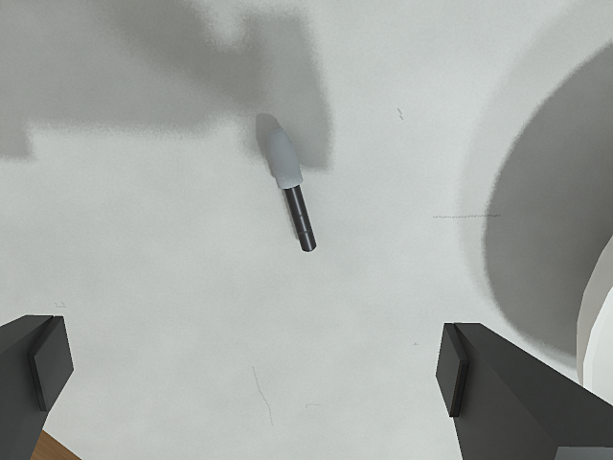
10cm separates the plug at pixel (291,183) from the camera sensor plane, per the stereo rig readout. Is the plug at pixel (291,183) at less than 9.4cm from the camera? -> no
